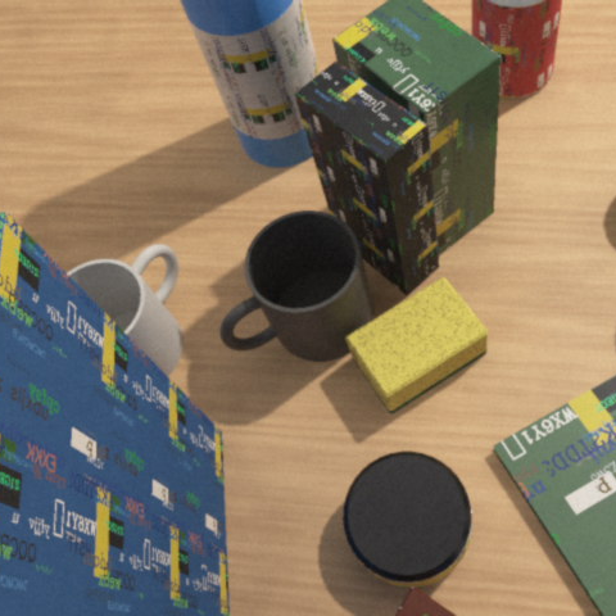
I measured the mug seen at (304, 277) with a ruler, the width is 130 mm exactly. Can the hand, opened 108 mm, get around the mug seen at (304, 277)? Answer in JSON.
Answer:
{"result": false}
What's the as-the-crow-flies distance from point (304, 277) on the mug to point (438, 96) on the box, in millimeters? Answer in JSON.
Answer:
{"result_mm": 290}
